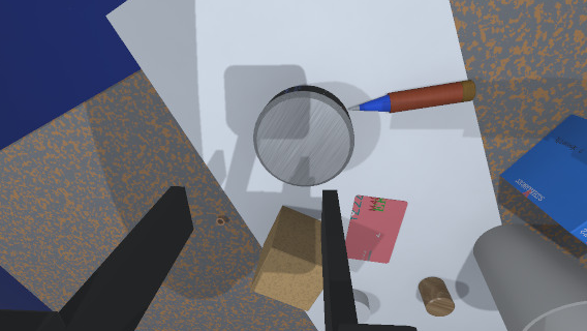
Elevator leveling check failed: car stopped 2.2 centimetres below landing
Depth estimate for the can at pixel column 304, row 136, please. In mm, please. 223 millimeters.
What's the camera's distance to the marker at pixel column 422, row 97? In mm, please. 218 millimeters.
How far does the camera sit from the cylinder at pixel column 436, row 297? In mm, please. 294 millimeters.
